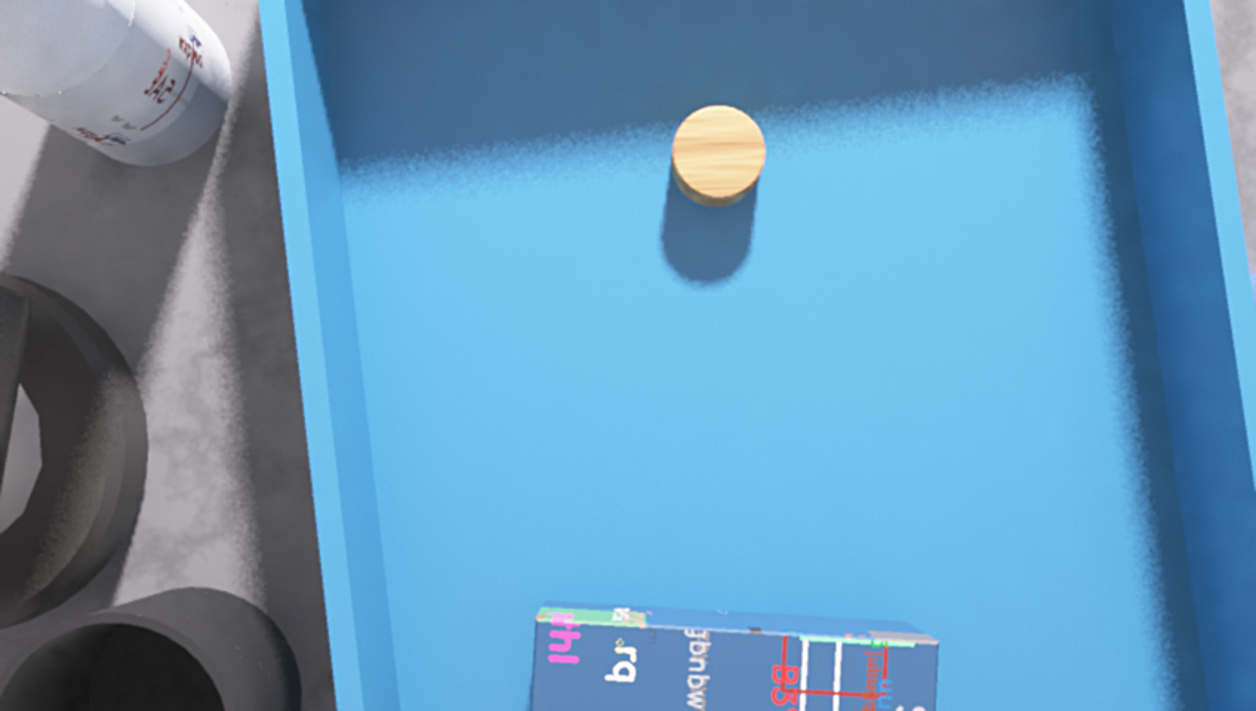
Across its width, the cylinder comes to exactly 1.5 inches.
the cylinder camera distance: 26.3 inches
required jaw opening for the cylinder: 1.5 inches
